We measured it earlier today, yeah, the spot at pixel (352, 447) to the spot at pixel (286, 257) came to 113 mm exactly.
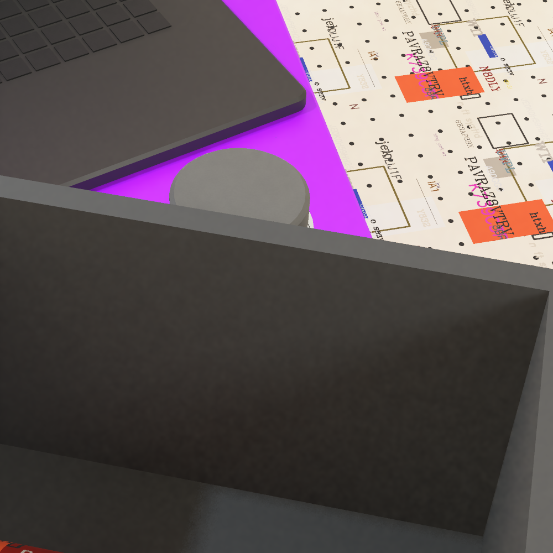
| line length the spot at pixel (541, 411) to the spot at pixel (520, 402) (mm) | 78 |
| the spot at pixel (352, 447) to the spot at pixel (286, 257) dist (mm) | 113 |
